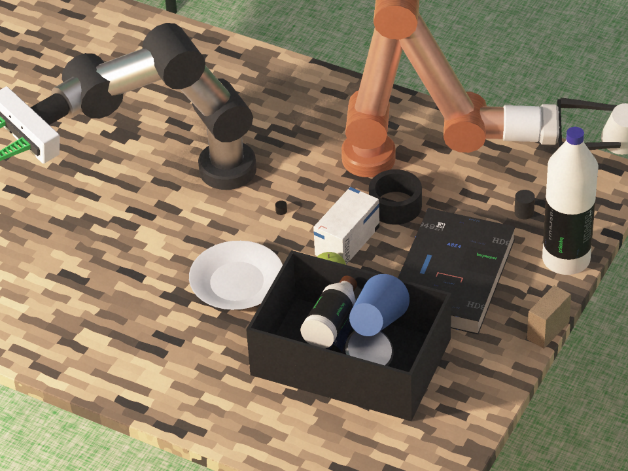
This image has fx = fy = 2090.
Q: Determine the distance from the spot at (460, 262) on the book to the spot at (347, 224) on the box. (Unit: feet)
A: 0.7 feet.
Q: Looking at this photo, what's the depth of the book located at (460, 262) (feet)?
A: 12.4 feet.
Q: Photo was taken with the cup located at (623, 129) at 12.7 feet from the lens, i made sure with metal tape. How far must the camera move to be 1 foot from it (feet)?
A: 11.7 feet.
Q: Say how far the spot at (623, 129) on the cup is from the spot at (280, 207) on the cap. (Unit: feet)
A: 2.1 feet.
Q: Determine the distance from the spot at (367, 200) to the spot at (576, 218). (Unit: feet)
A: 1.3 feet.
